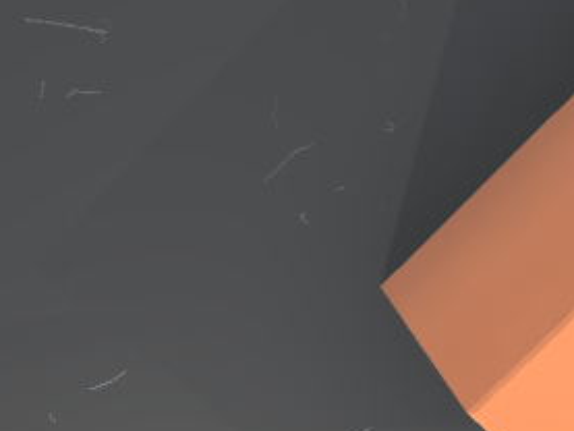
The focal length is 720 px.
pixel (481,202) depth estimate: 18.1 centimetres
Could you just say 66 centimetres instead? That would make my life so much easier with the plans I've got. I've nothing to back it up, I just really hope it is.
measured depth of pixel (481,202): 18.1 centimetres
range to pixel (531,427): 12.2 centimetres
